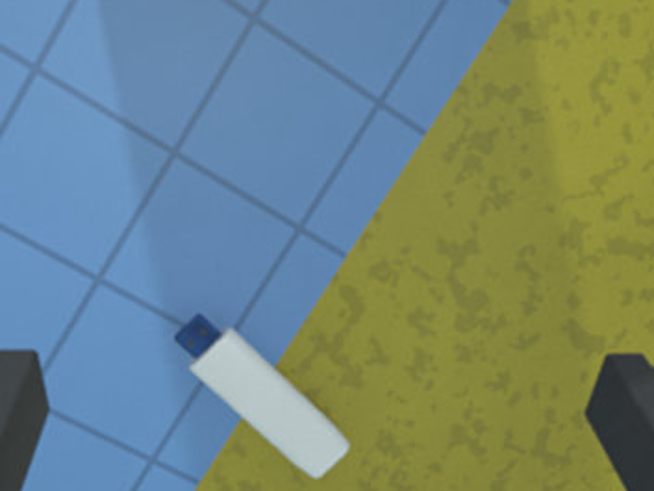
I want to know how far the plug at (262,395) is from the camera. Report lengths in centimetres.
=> 15.4 cm
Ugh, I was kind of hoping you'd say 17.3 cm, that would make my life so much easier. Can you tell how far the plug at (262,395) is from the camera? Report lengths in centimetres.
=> 15.4 cm
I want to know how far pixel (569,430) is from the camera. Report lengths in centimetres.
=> 18.2 cm
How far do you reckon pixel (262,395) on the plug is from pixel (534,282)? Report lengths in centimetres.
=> 7 cm
